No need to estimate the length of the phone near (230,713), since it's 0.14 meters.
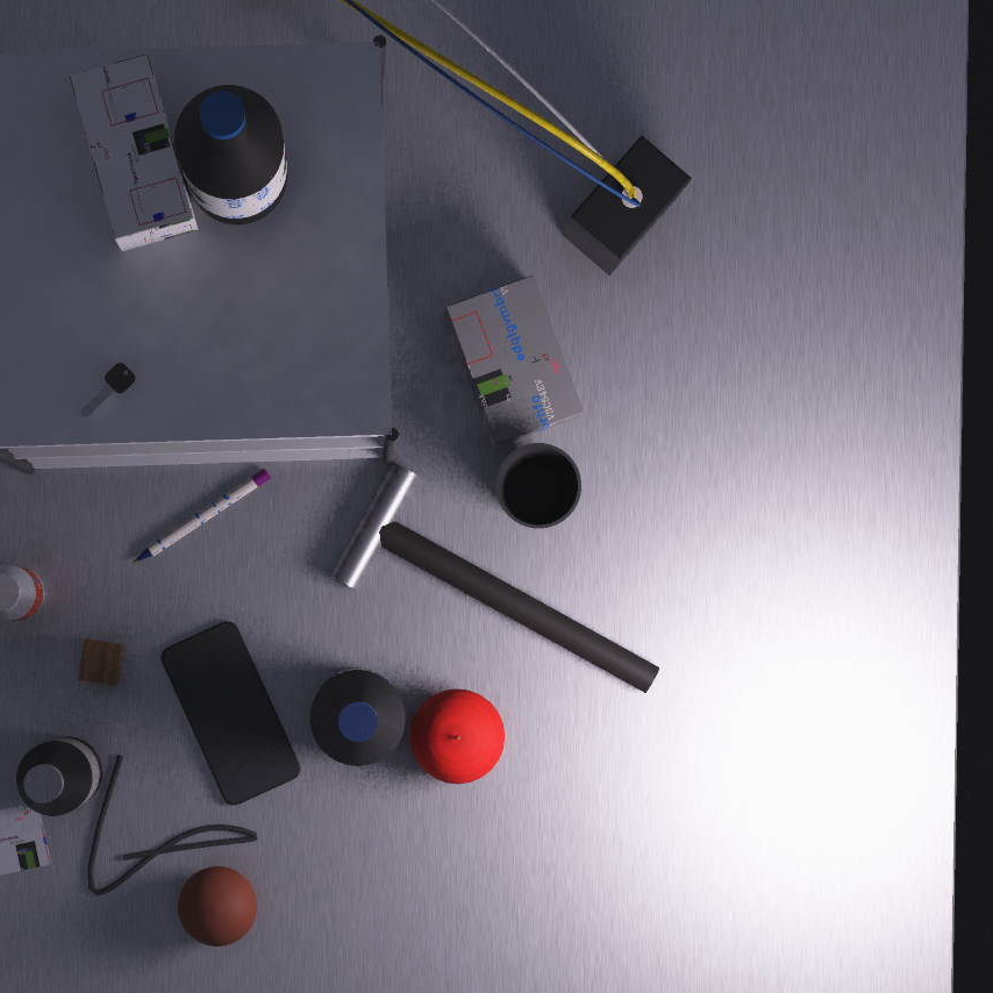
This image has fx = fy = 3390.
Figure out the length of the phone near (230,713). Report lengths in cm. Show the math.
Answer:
True span ≈ 14.0 cm (your figure)
There's nothing to calculate: the length is 14.0 cm.
